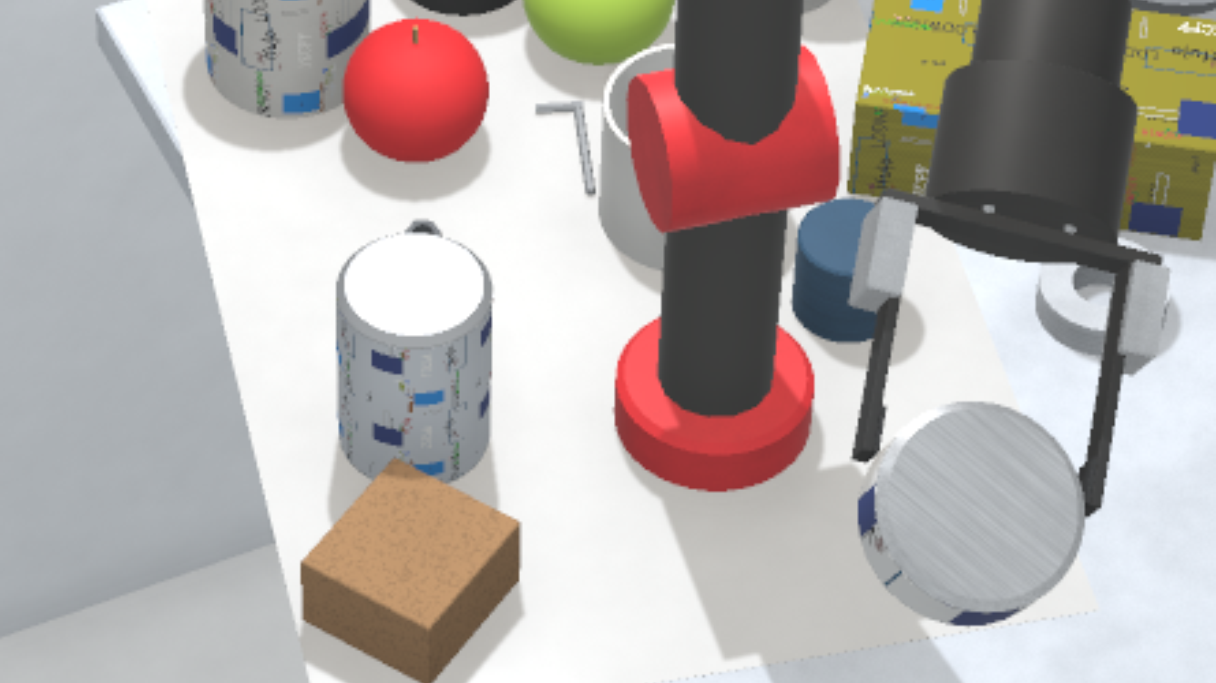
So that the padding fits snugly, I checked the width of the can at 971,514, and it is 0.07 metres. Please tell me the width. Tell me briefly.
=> 0.07 metres wide.
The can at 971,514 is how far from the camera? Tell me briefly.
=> 1.39 metres from the camera.
